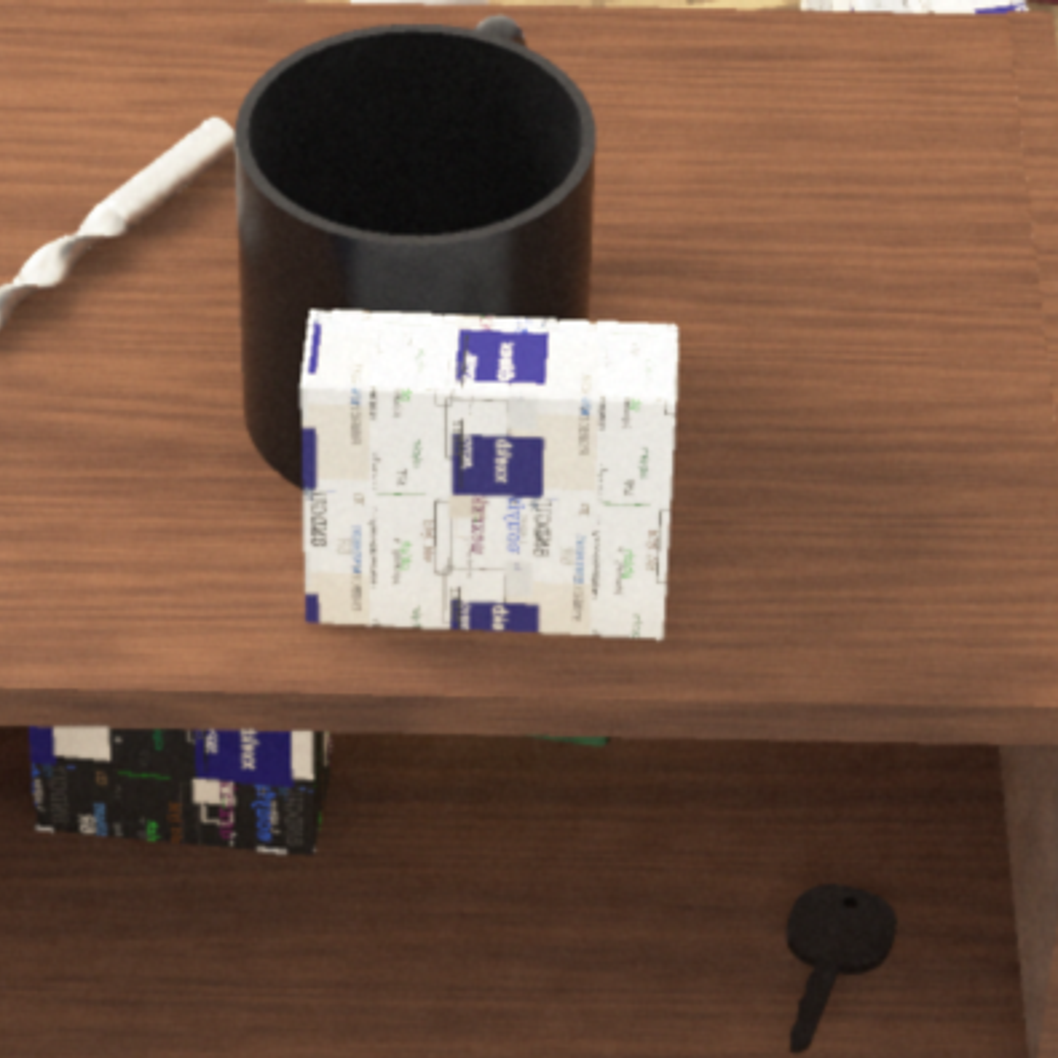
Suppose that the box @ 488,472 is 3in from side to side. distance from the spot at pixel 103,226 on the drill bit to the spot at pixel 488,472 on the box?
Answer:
6.4in
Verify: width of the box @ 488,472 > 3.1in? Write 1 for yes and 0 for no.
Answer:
0
